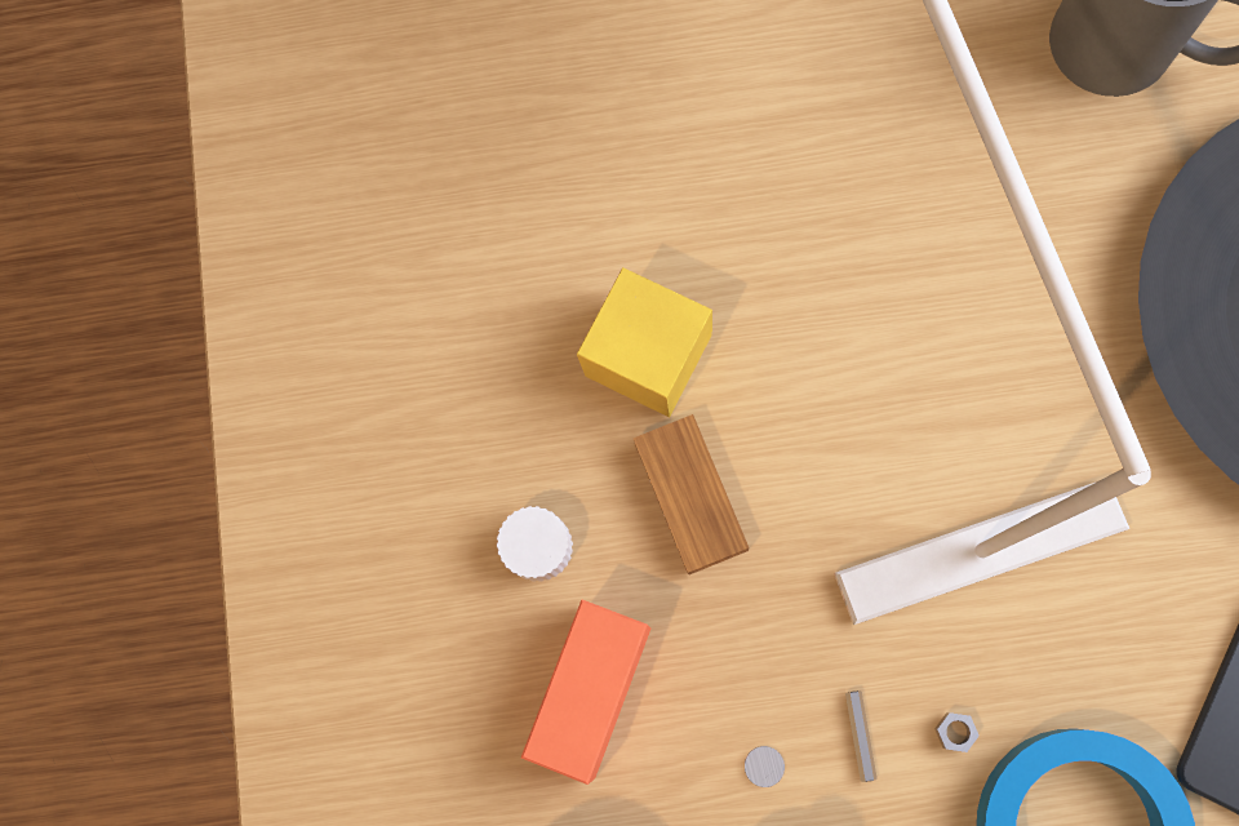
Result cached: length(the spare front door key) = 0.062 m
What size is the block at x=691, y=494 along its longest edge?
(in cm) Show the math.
Distance from the camera ≈ 74.7 cm
Endpoints: (663, 426), (719, 562)
Span in pixels = √((719 − 663)² + (562 − 426)²) = 147 px
Focal length ≈ 1340 px
Actual span = distance from the camera × span in pixels ÷ focal length = 74.7 × 147 ÷ 1340 = 8.2 cm
